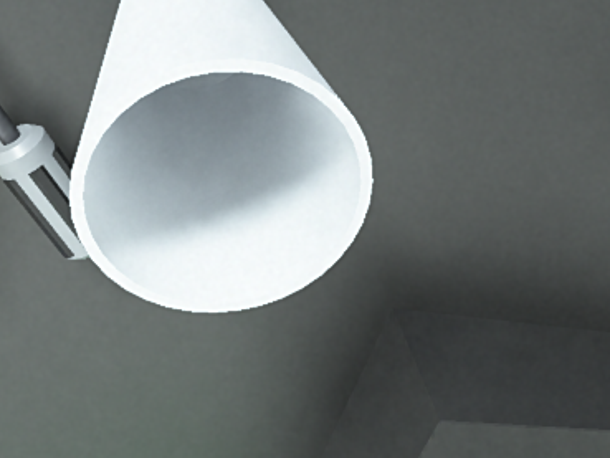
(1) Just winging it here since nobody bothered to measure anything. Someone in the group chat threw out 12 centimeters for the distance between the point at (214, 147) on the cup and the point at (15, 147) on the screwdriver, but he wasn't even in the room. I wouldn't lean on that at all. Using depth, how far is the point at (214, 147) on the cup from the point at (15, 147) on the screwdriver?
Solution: About 7.2 centimeters
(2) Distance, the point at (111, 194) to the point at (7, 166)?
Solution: About 8.2 centimeters
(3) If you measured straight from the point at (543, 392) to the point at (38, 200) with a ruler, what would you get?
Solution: About 24.3 centimeters
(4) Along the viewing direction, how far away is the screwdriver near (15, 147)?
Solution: About 27.4 centimeters
